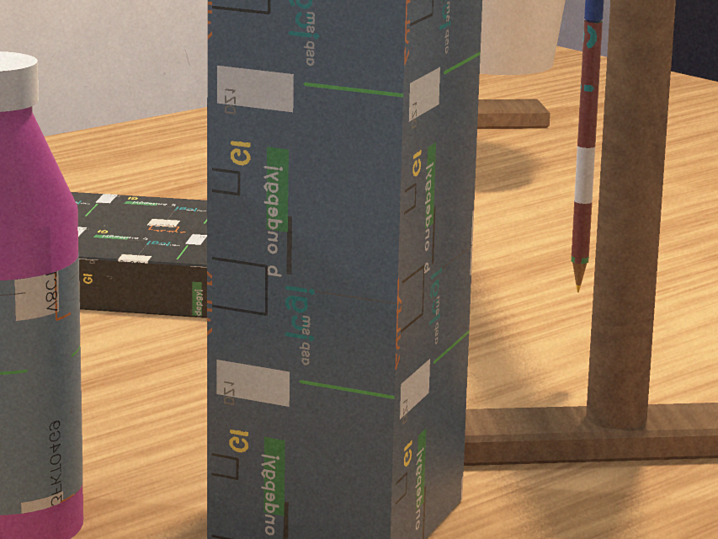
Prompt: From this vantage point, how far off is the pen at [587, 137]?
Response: 82.9cm

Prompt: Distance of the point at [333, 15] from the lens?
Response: 64.2cm

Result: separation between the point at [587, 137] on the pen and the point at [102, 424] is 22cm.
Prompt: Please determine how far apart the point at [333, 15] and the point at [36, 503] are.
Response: 19.2cm

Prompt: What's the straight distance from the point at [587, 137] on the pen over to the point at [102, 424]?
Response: 22cm

